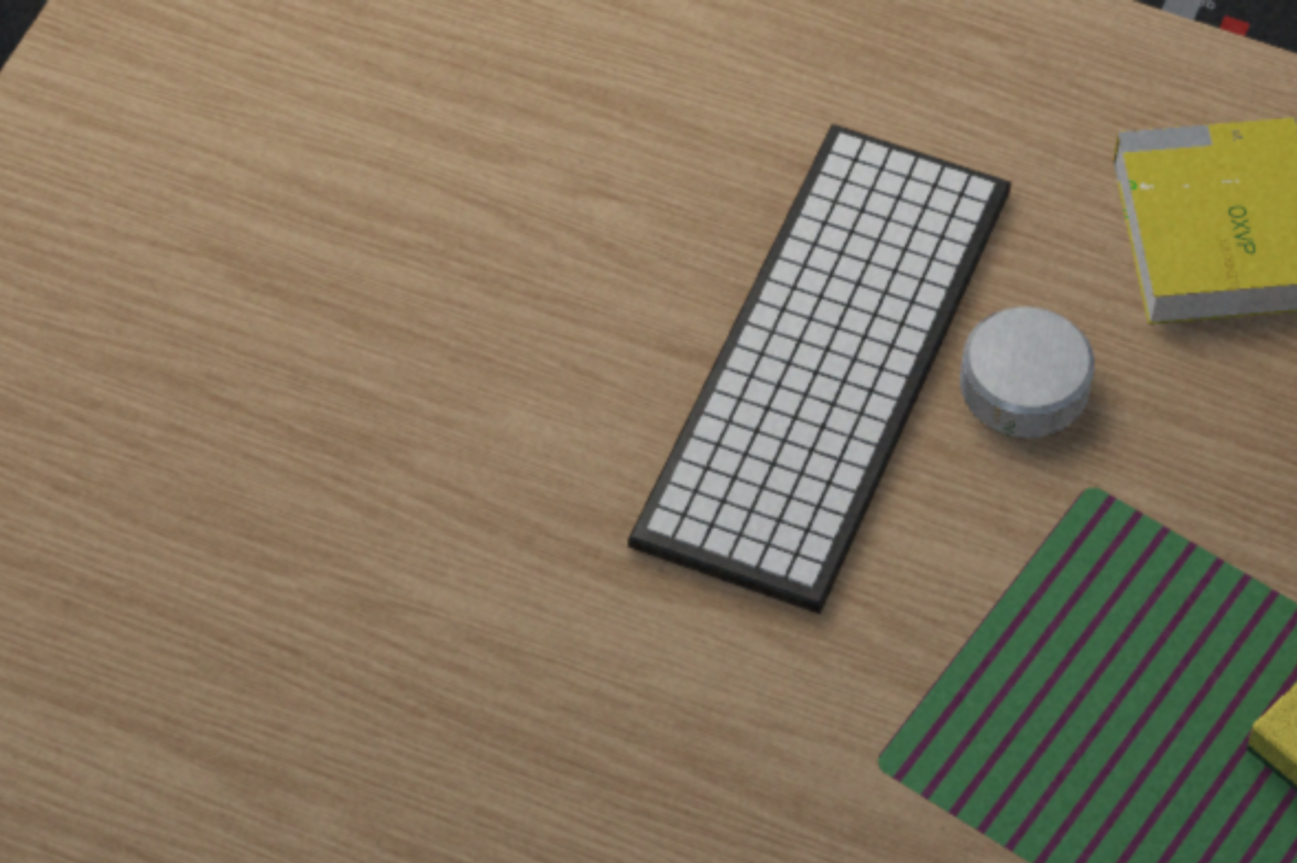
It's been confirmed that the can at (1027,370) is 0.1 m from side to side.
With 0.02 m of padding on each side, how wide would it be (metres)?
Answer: 0.14
